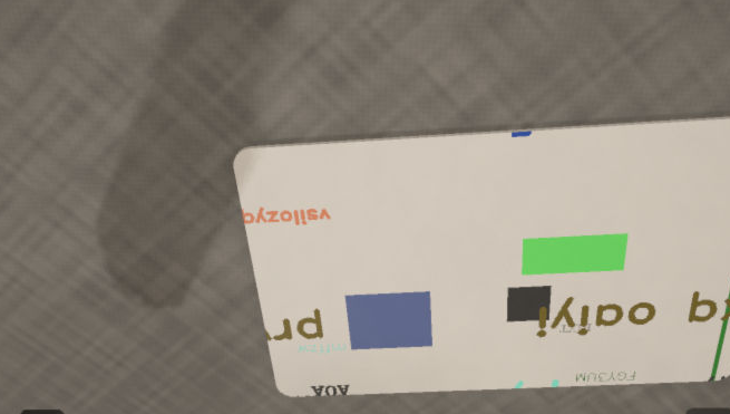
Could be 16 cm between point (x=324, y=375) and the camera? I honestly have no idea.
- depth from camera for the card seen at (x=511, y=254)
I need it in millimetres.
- 128 mm
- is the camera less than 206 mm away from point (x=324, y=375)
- yes
